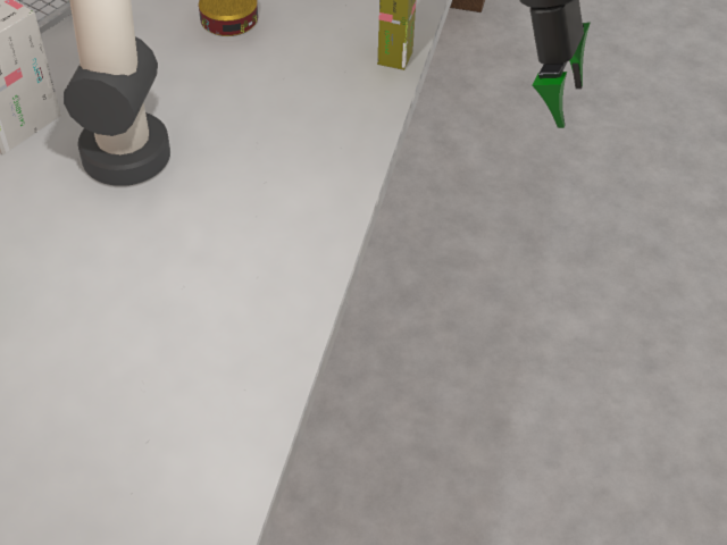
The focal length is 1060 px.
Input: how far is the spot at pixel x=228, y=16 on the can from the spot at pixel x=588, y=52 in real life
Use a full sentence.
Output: As the crow flies, the spot at pixel x=228, y=16 on the can to the spot at pixel x=588, y=52 is 1.57 metres.
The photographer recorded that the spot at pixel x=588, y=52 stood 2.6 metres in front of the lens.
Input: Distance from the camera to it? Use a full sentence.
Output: The range from the camera to the spot at pixel x=588, y=52 is 2.6 metres.
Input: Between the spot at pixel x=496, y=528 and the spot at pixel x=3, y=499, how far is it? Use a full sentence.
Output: A string stretched from the spot at pixel x=3, y=499 to the spot at pixel x=496, y=528 would measure 1 metre.
